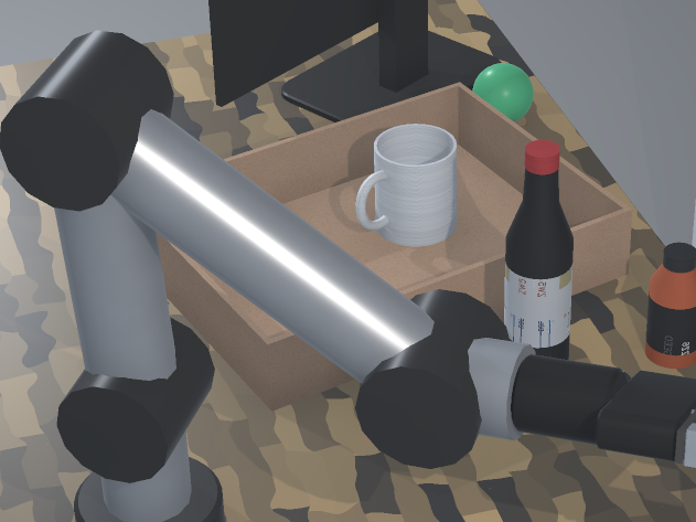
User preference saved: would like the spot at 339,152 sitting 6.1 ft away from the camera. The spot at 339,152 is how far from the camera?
It's roughly 7 ft from the lens.
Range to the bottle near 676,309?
Roughly 6 ft from the viewpoint.
